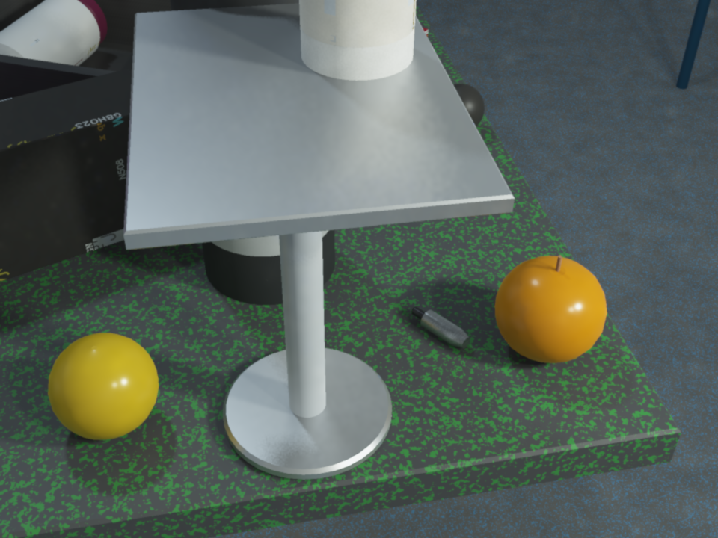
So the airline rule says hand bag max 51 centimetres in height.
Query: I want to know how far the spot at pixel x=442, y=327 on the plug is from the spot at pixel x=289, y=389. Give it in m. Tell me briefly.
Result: Close to 0.11 meters.
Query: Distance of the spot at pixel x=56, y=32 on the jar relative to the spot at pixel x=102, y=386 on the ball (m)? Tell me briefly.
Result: That's roughly 0.425 meters.
